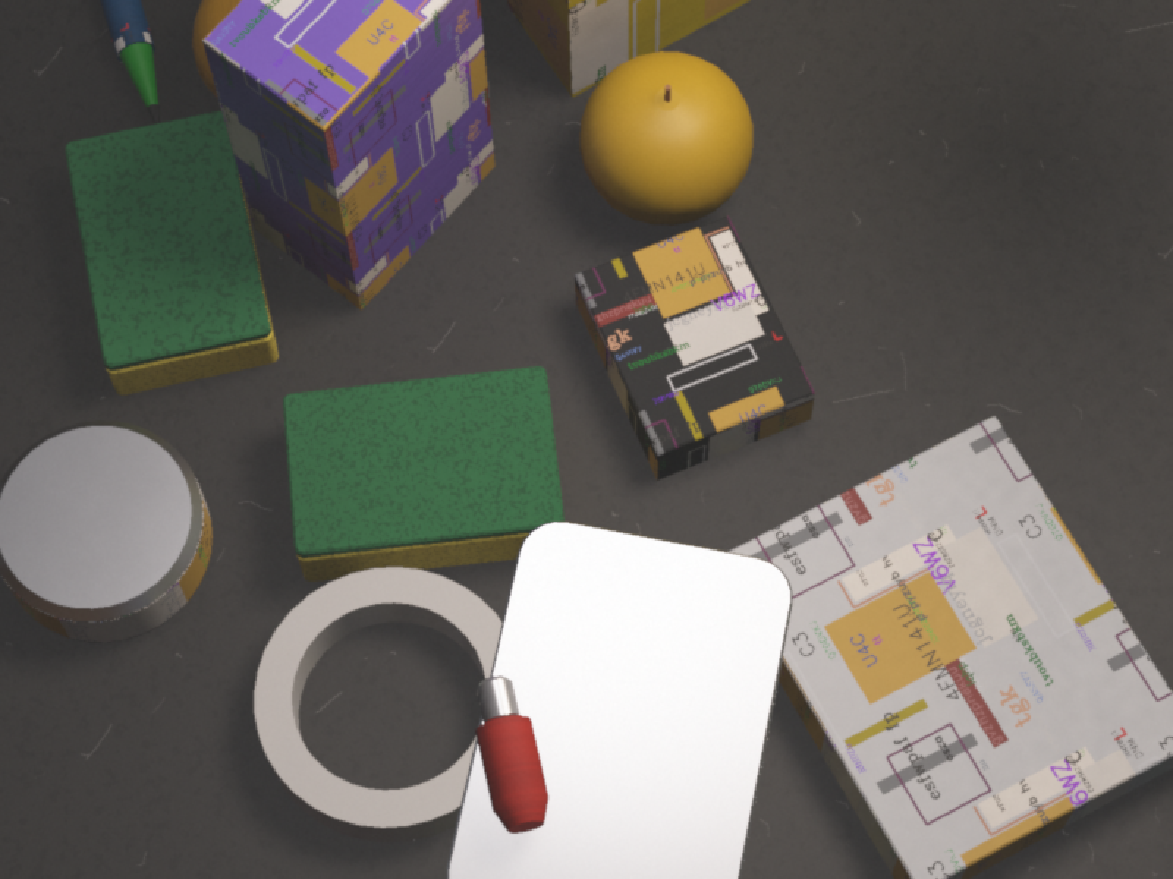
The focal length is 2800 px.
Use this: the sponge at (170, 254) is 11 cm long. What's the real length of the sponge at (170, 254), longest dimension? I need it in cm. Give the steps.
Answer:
Real span = 11.0 cm (given)
Answer: 11.0 cm
